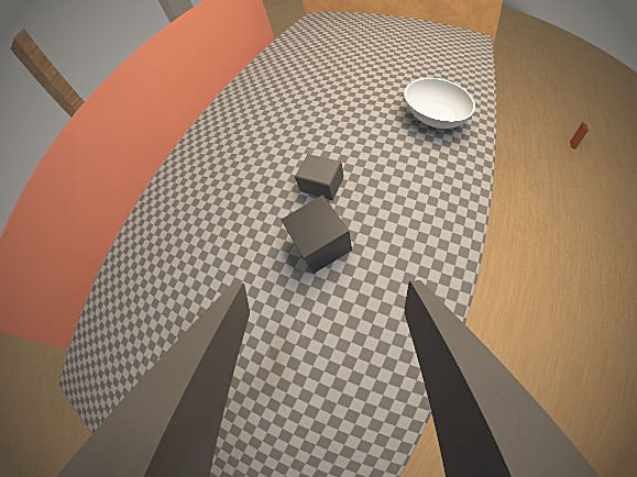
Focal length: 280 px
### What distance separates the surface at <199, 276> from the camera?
about 34.9 centimeters

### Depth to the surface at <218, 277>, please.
about 34.3 centimeters

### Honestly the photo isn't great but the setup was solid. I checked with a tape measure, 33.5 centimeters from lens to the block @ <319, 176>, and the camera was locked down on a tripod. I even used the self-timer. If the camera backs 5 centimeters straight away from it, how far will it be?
38.5 centimeters

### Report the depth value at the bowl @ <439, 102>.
about 40.1 centimeters

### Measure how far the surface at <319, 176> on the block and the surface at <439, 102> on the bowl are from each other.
about 26.7 centimeters

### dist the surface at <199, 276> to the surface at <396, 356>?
about 27 centimeters

